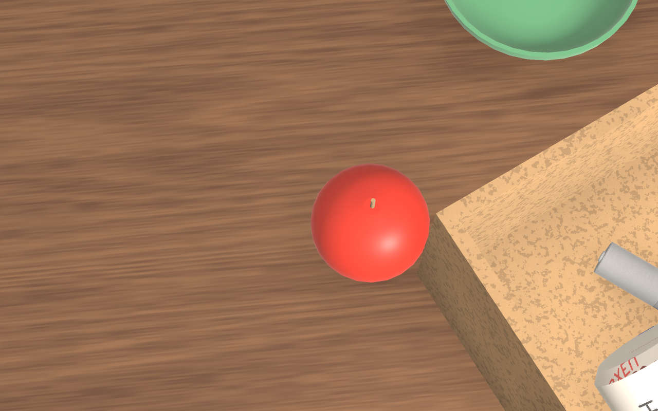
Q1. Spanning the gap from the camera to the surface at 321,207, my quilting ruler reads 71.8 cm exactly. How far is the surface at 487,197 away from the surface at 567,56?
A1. 17.8 cm

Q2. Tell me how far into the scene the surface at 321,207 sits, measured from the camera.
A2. 71.8 cm

